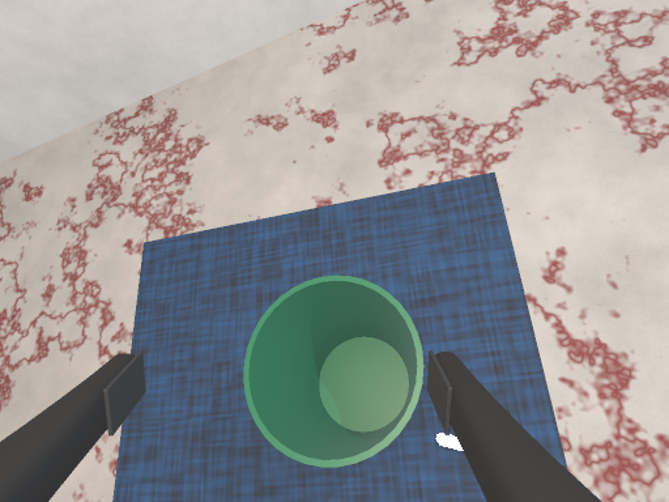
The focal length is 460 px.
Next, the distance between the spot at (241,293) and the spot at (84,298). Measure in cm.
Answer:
about 14.7 cm
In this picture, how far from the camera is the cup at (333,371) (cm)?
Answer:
about 29.6 cm
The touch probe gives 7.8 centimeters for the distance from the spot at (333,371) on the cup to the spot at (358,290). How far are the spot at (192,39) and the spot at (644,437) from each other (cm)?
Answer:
about 62.3 cm
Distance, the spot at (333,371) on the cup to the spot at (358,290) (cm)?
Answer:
7.8 cm
